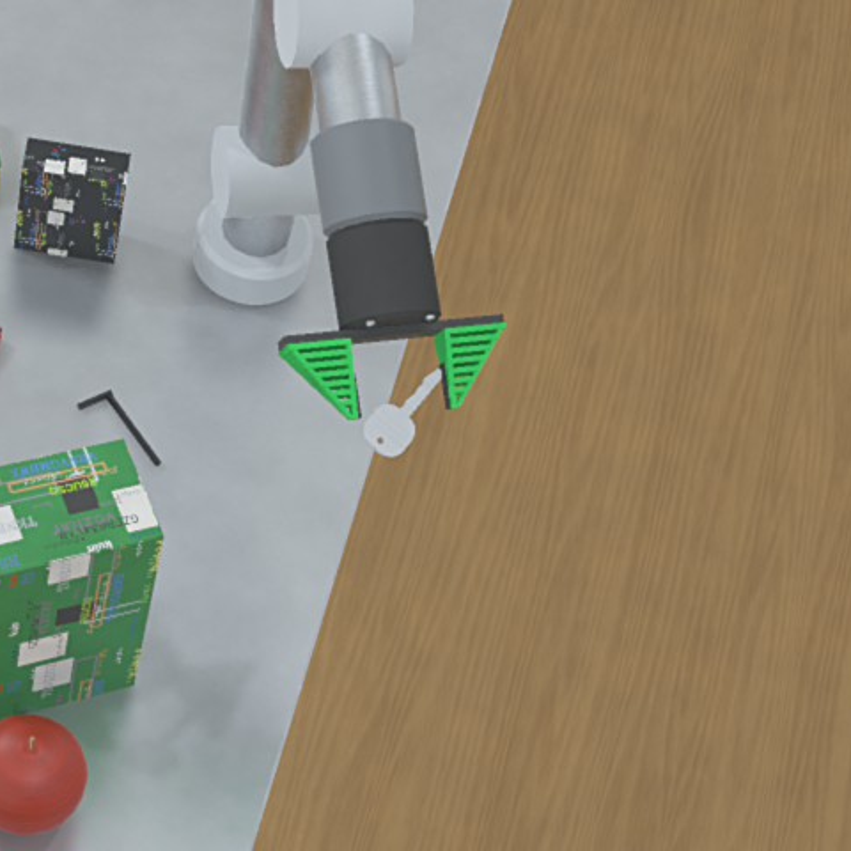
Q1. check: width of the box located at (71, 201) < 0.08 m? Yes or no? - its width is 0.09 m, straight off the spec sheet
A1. No.

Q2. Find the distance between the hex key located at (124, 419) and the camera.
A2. Approx. 2.3 m.

